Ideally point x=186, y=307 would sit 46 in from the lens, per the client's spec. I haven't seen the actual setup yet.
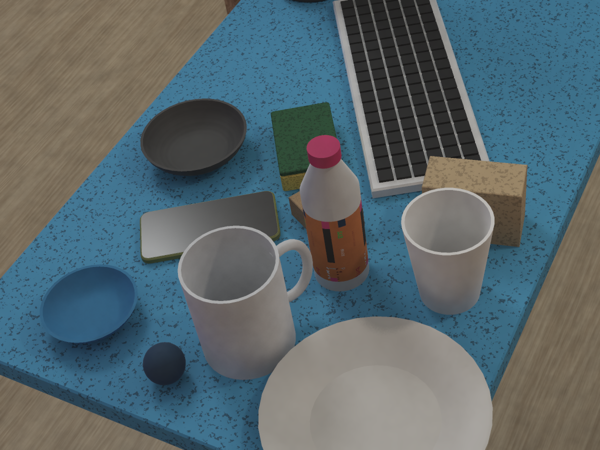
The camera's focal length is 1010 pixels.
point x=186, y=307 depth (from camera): 39.9 in
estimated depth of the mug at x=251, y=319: 34.8 in
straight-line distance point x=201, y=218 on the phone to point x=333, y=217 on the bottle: 8.3 in
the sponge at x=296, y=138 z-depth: 44.1 in
